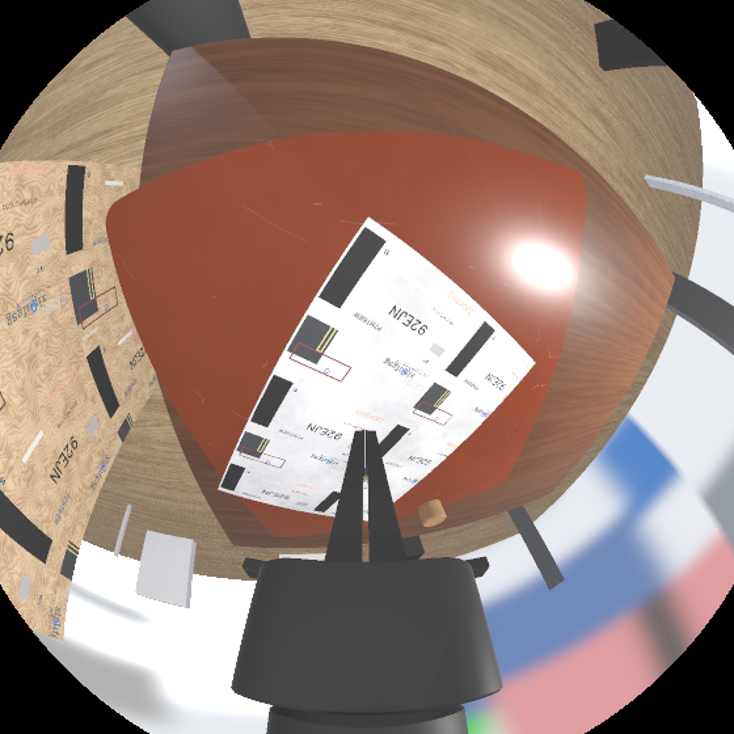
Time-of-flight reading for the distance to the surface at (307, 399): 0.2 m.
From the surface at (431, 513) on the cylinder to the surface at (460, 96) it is 0.436 m.
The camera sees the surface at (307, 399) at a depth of 0.2 m.
